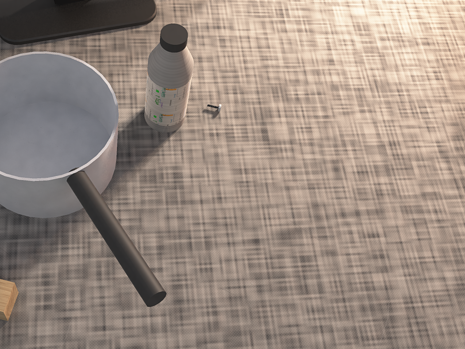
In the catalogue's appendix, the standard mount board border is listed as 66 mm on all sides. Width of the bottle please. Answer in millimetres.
Approximately 50 mm.
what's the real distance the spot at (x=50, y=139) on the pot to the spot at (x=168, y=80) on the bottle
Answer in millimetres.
Approximately 175 mm.
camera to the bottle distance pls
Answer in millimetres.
Approximately 726 mm.
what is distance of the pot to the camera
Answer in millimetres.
Approximately 792 mm.
